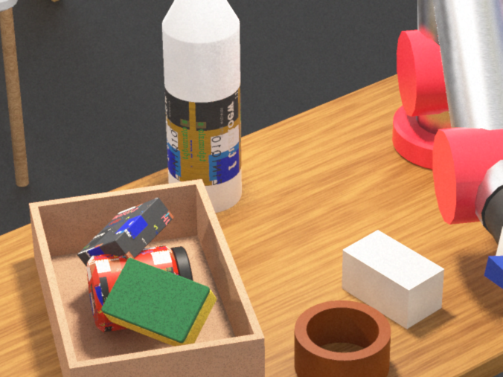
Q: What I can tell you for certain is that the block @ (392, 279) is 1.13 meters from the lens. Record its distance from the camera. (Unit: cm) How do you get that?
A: Depth = 113.0 cm, as given
Answer: 113.0 cm
